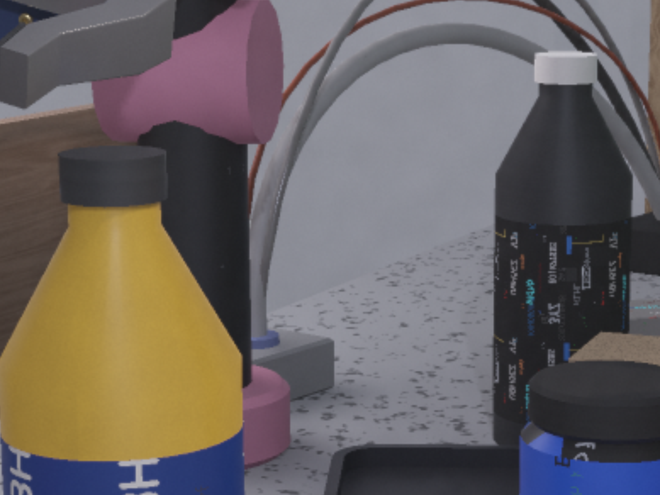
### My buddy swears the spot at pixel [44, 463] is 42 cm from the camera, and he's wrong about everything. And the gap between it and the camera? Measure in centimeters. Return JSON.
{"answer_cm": 50.7}

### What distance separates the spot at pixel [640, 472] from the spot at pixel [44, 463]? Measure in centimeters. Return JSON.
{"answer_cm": 19.7}

